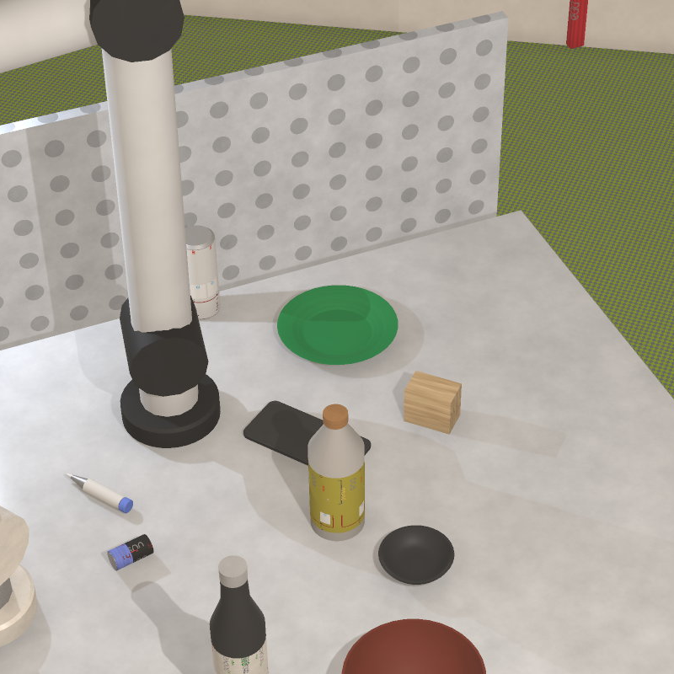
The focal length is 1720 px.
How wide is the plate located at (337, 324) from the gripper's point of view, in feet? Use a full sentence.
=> The plate located at (337, 324) measures 0.5 feet across.
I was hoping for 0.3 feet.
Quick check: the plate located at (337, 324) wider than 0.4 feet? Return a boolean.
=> True
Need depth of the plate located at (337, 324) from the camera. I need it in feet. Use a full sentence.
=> The camera sees the plate located at (337, 324) at a depth of 8 feet.
